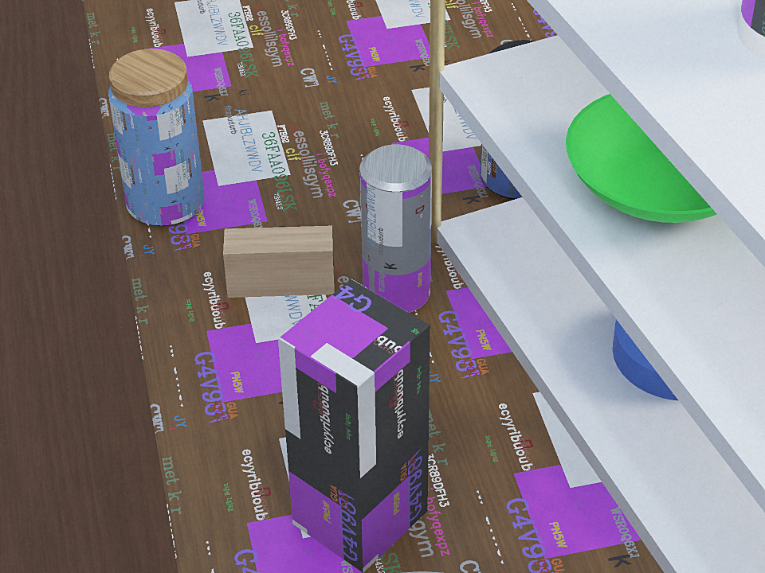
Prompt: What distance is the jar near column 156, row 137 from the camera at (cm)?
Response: approximately 127 centimetres

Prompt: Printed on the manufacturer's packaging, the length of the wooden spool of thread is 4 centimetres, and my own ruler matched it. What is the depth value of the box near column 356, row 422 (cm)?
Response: approximately 98 centimetres

